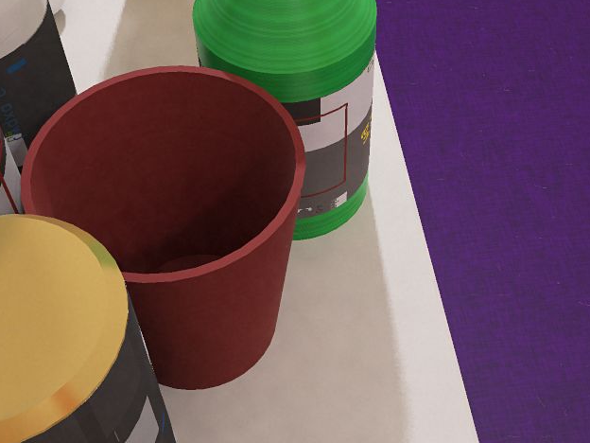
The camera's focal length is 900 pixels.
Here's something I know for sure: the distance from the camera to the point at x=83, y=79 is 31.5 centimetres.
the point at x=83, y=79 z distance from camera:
31.5 centimetres
